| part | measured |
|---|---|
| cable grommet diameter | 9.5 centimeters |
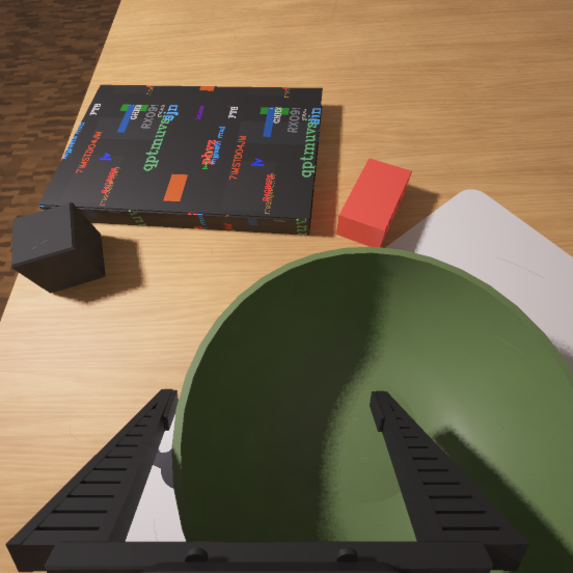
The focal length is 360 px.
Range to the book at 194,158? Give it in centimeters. Around 23.7 centimeters
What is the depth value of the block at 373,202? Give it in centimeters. Around 20.7 centimeters
